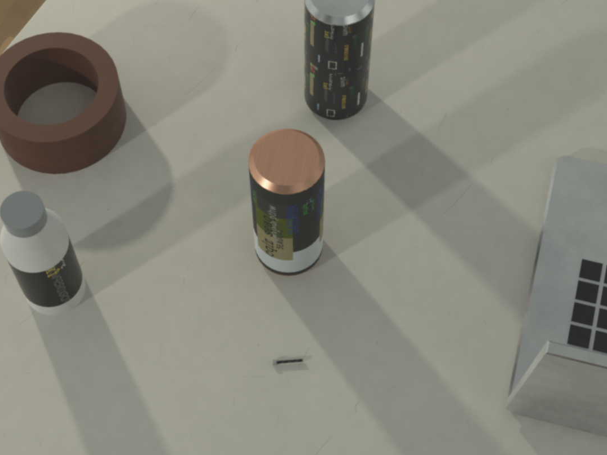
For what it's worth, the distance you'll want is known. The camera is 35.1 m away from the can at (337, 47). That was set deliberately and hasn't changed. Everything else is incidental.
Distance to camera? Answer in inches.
Roughly 35.1 inches. The 35.1 m figure must have the wrong number or unit.
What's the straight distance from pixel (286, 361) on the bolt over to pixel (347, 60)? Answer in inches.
9.3 inches
